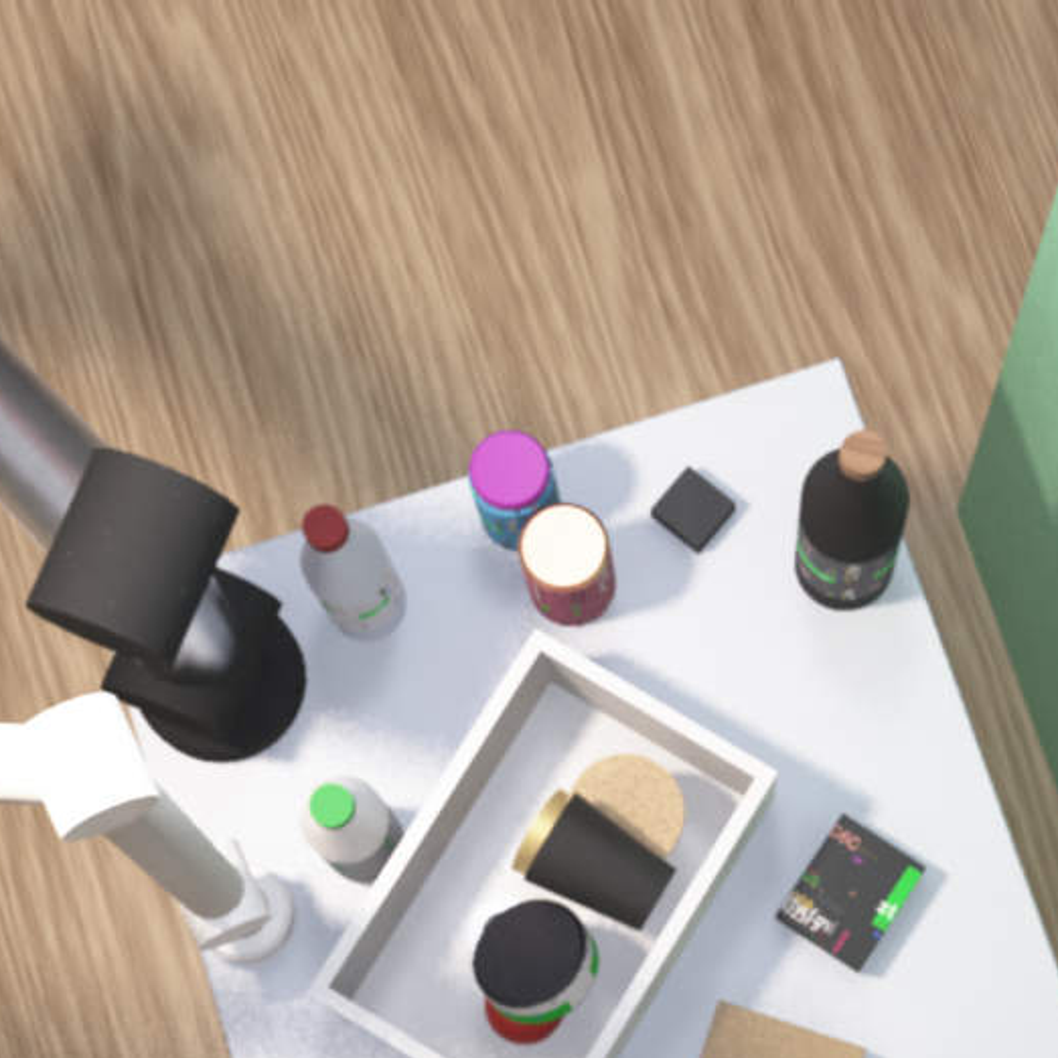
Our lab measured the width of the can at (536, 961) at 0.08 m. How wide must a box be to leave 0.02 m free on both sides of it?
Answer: 0.12 m
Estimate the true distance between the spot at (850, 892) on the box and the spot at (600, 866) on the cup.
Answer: 0.2 m
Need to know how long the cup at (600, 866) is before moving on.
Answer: 0.09 m
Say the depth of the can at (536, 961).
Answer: 1.9 m
